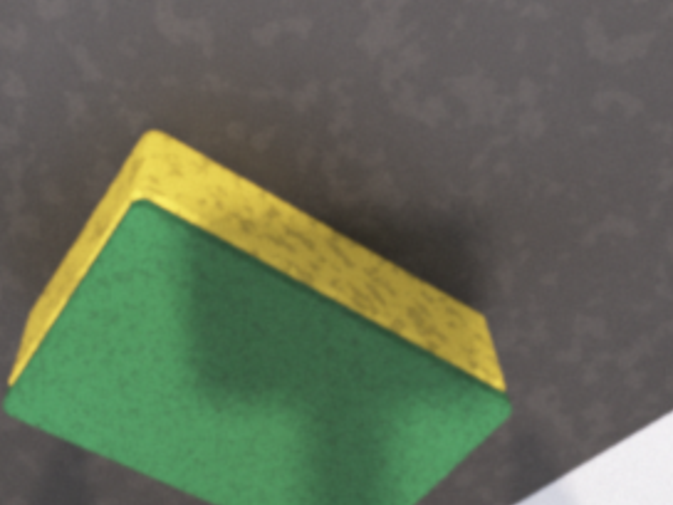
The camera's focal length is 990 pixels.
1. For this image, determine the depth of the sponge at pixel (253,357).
I'd estimate 20.6 cm.
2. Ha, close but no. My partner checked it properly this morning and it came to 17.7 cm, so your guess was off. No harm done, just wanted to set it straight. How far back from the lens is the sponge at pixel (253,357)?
Depth: 17.7 cm.
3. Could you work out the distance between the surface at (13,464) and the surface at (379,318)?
Straight line: 10.4 cm.
